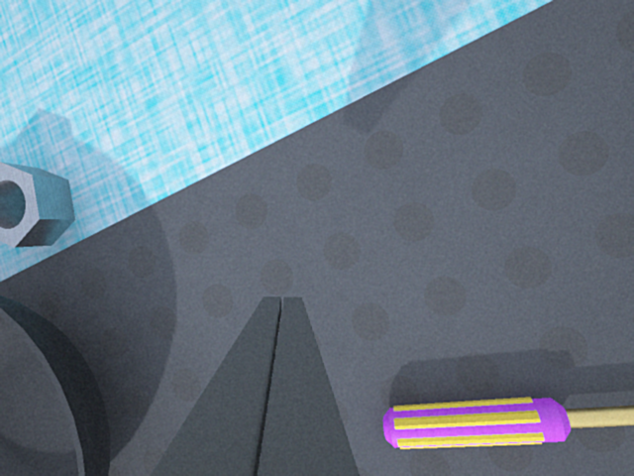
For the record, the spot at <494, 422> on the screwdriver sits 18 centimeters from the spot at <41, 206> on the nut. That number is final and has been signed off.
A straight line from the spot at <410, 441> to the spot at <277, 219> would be 9 centimeters long.
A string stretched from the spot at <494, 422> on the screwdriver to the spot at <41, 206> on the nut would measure 18 centimeters.
